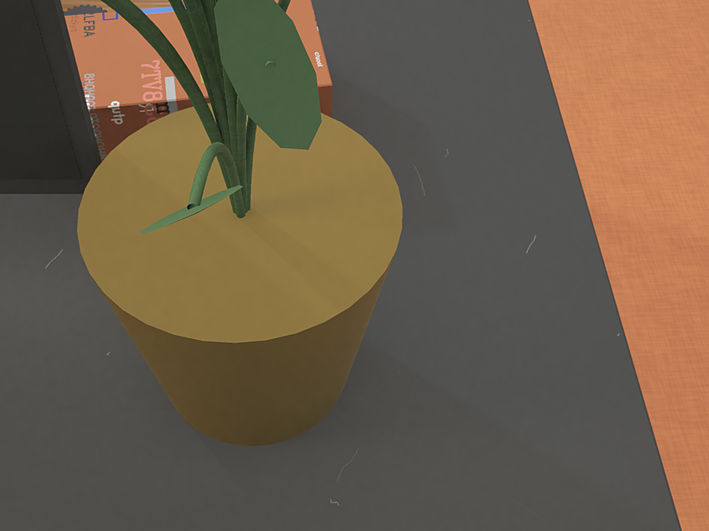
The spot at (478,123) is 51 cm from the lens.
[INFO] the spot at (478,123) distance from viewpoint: 51 cm.
